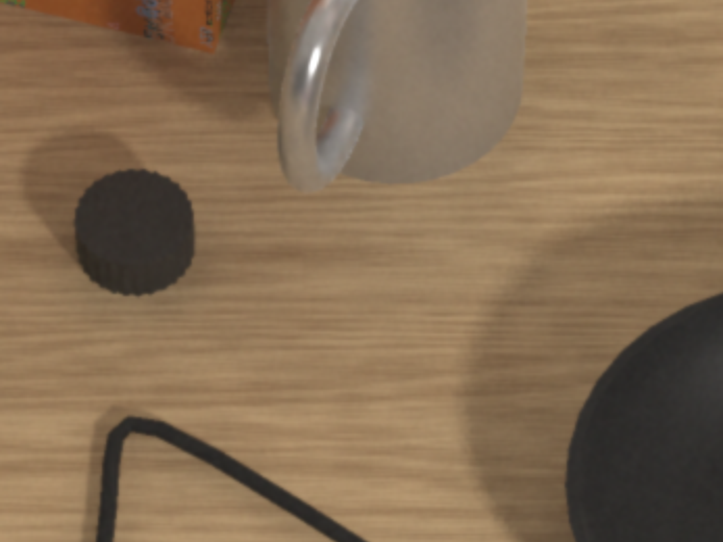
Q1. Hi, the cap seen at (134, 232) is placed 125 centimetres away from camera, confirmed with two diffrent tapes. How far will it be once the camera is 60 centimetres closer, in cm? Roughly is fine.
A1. 65 centimetres

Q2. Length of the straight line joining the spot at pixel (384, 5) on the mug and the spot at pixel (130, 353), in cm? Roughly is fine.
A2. approximately 11 centimetres

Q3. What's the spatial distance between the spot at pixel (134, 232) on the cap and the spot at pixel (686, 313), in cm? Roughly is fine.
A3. approximately 15 centimetres

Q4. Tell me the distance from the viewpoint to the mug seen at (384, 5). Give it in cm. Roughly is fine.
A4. approximately 121 centimetres

